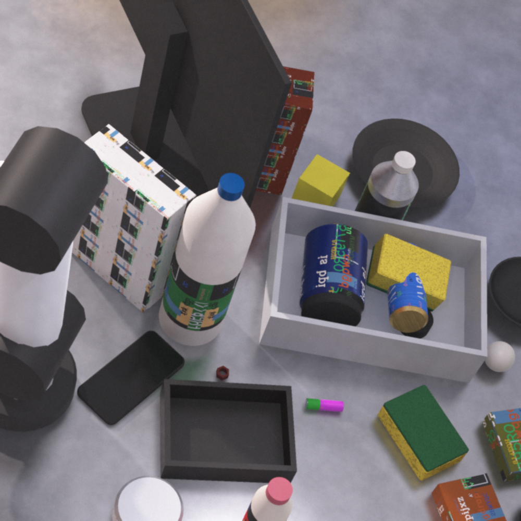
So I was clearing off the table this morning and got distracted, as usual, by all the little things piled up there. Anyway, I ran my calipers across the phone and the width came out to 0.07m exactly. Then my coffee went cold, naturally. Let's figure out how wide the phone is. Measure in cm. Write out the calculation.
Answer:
Physical span ~ 7.0 cm (as stated)
No estimate is needed, so the answer is 7.0 cm.
